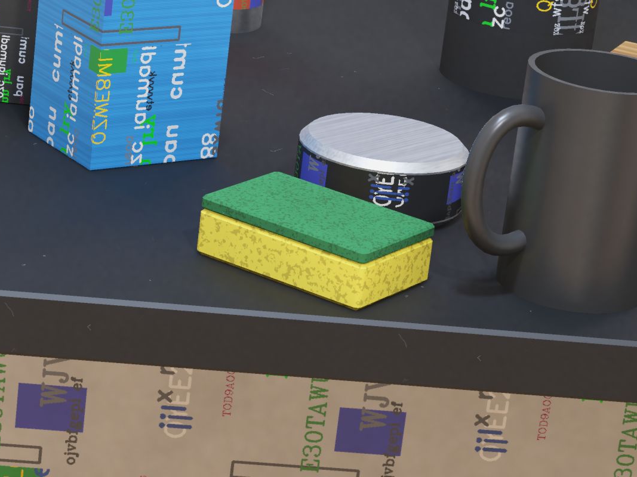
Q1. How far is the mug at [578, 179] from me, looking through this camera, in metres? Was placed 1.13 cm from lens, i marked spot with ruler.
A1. About 1.13 m, going by the photo. Is 1.13 cm a typo?

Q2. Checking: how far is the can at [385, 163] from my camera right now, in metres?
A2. 1.213 m

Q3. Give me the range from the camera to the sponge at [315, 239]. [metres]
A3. 1.122 m

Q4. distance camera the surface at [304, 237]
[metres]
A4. 1.125 m

